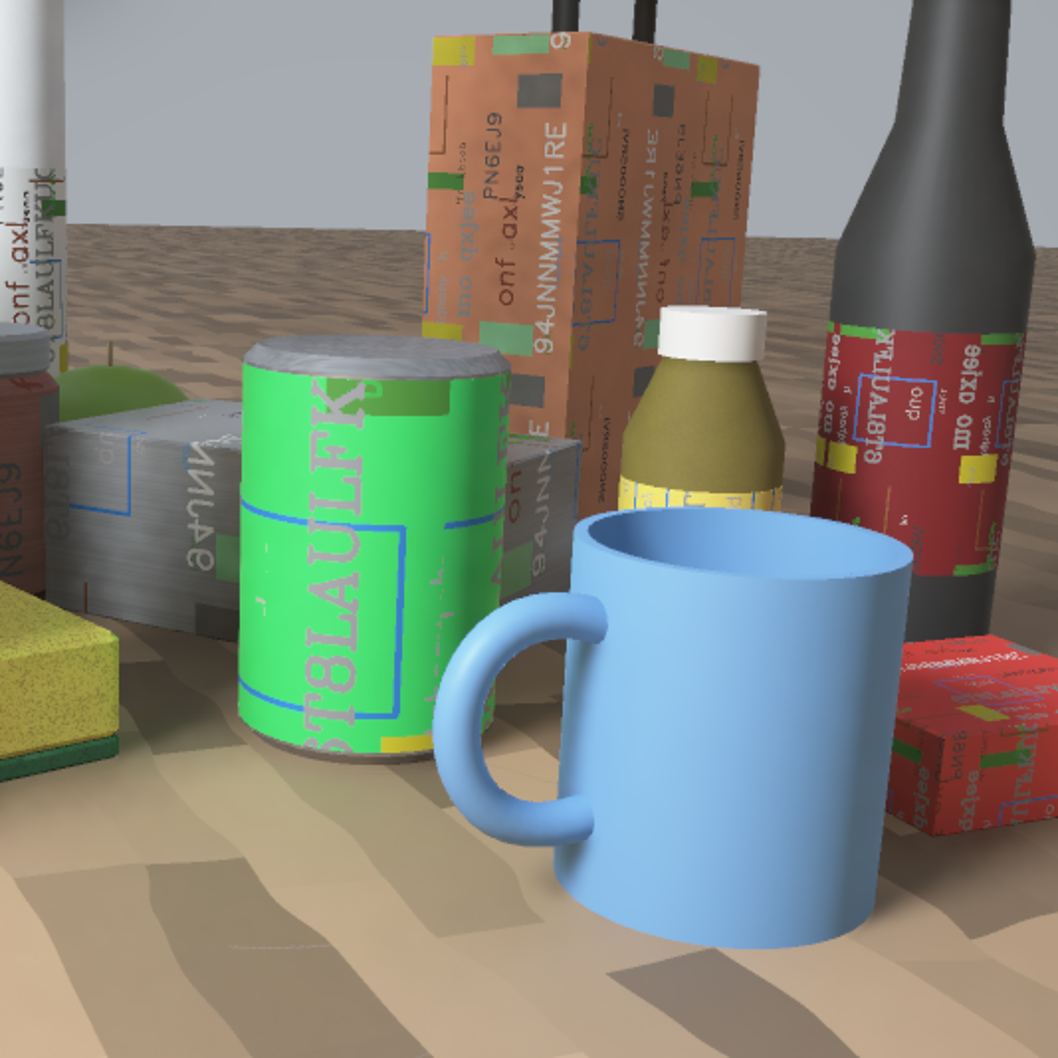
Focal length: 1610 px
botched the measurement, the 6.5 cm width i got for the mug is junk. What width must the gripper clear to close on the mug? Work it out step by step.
Distance ~ 33.5 cm
Edges: (438, 694), (891, 745)
Size in pixels = sqrt((891 - 438)**2 + (745 - 694)**2) = 456 px
Real size = distance * size in pixels / focal length = 33.5 * 456 / 1610 = 9.5 cm
